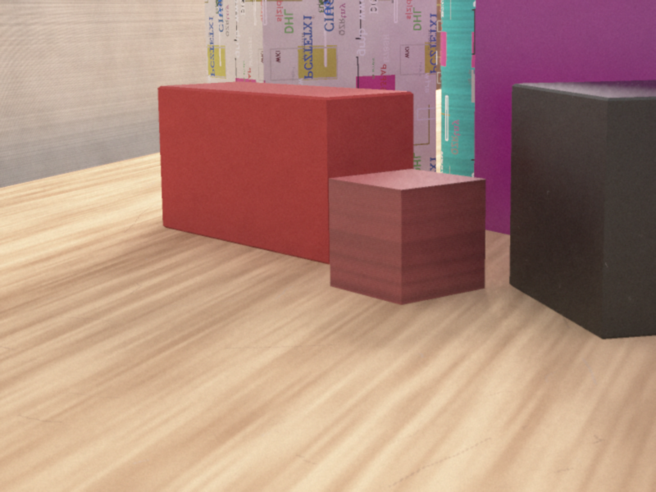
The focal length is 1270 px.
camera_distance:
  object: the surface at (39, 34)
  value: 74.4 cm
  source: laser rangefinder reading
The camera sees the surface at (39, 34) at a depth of 74.4 cm.
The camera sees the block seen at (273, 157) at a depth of 41.8 cm.
